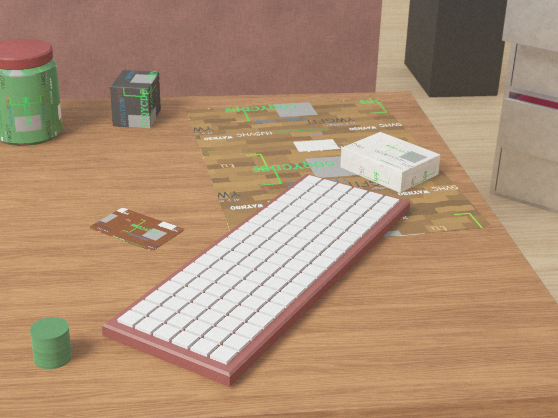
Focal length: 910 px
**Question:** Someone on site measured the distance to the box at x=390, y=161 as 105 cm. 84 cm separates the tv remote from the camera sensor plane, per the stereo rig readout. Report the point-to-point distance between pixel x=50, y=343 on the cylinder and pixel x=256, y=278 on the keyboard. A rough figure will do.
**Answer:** I get 20 cm.

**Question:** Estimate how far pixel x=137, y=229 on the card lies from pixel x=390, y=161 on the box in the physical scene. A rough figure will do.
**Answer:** I get 30 cm.

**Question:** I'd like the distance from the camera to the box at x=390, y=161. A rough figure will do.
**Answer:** The camera is 105 cm from the box at x=390, y=161.

